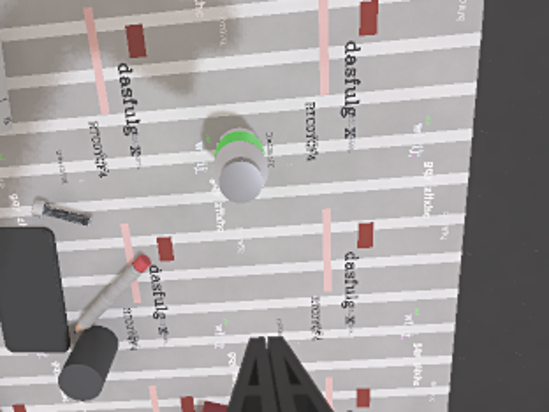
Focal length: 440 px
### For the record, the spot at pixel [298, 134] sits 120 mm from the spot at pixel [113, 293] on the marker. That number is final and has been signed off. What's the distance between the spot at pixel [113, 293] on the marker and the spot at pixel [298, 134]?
120 mm

